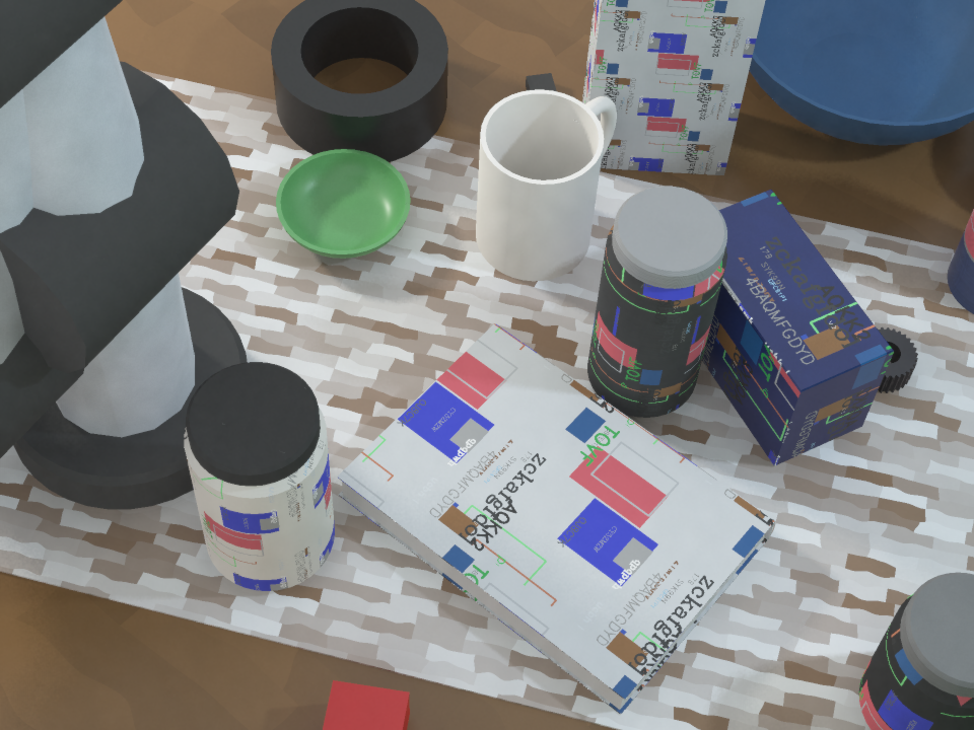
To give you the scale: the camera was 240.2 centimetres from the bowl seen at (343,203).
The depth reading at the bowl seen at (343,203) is 240.2 centimetres.
